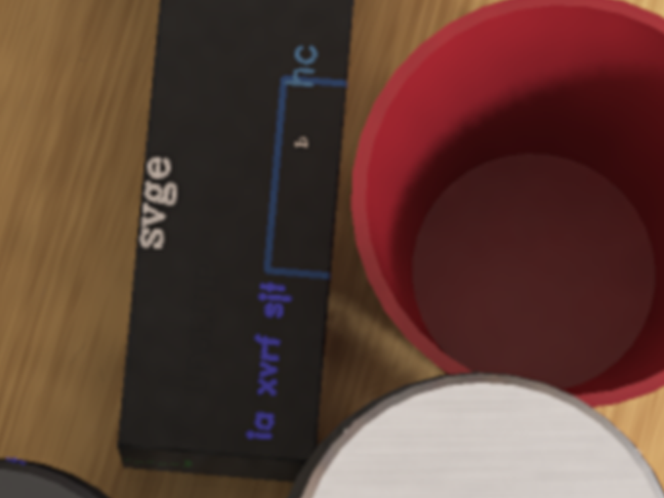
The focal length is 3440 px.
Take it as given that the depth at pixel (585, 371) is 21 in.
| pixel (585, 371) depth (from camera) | 21 in |
